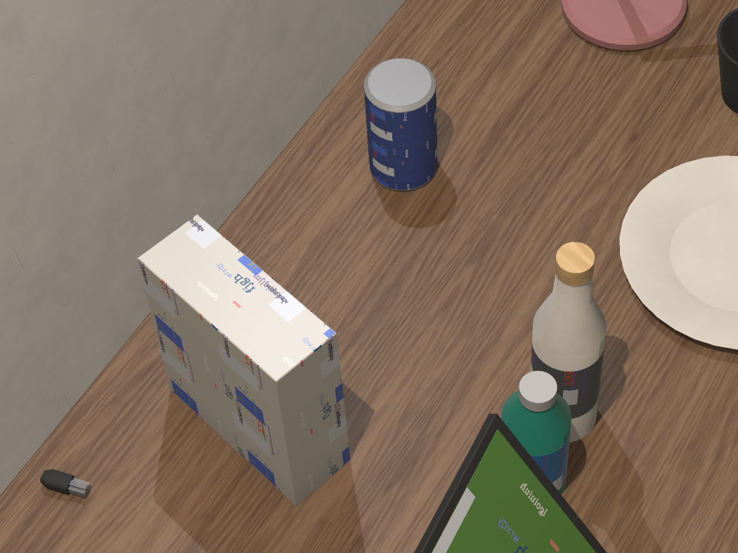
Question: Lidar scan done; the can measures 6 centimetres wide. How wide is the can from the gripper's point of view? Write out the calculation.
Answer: True span ≈ 6.0 cm (given)
Answer: 6.0 cm
